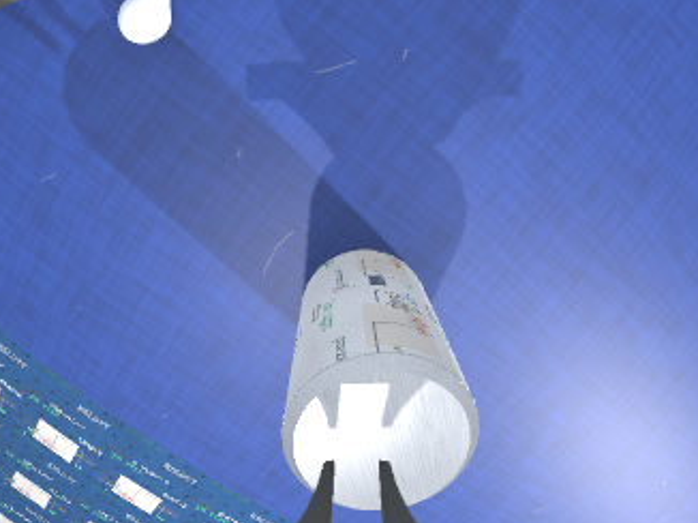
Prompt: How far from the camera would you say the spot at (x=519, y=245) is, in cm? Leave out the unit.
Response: 26.6

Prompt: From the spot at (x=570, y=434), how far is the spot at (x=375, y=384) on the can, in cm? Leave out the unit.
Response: 22.3

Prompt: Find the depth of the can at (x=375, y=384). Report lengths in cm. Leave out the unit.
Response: 15

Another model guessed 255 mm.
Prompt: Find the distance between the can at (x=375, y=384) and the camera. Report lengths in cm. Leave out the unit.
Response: 15

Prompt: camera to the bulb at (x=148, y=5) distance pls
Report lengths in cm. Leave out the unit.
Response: 20.2

